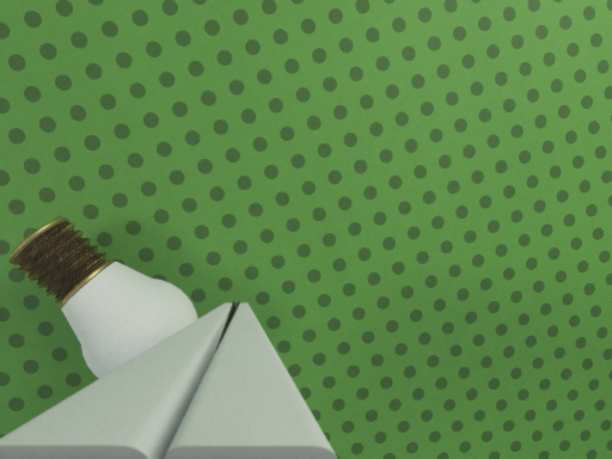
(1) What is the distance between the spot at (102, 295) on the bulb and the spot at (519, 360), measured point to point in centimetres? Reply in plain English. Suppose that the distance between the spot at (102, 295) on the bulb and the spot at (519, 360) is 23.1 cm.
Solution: The direct distance between the spot at (102, 295) on the bulb and the spot at (519, 360) works out to 23.1 cm.
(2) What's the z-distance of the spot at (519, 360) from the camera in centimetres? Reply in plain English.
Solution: The range from the camera to the spot at (519, 360) is 23.6 cm.
